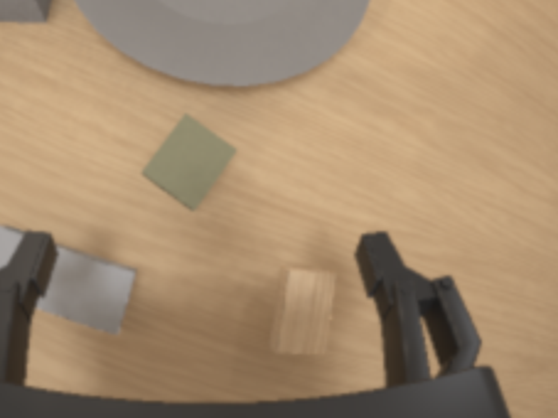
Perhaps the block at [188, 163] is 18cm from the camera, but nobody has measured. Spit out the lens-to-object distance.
Approximately 21.6cm.
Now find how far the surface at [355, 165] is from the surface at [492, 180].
Approximately 12.1cm.
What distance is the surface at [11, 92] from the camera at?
Approximately 20.5cm.
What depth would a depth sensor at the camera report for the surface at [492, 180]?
Approximately 29.6cm.
